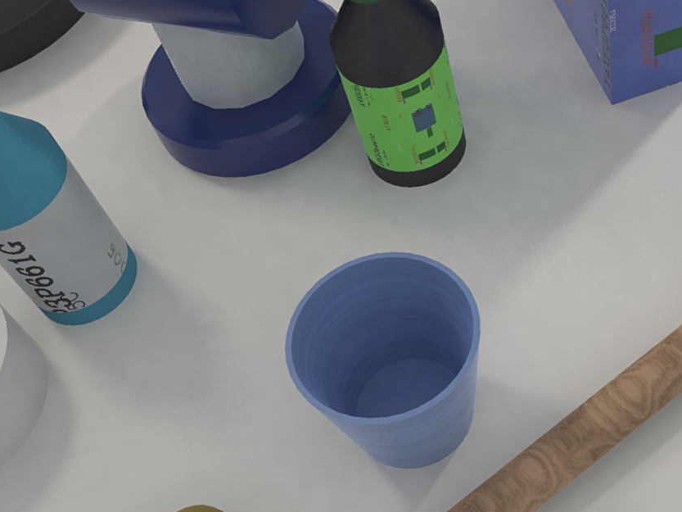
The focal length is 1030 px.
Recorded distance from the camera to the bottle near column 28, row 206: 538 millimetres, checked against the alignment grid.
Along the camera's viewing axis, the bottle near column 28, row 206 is 538 millimetres out.
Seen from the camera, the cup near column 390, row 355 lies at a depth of 542 millimetres.
